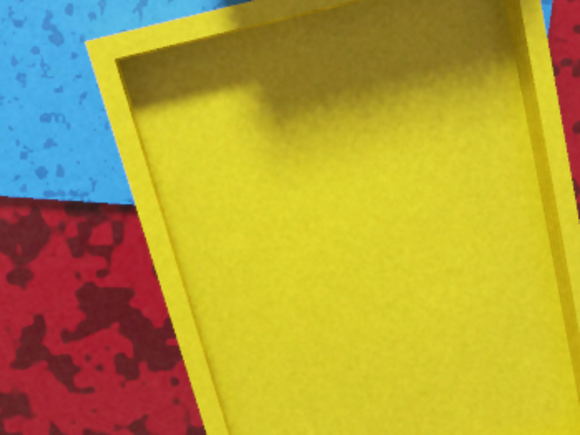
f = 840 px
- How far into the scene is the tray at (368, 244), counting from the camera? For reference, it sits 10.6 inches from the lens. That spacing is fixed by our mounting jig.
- 10.6 inches.
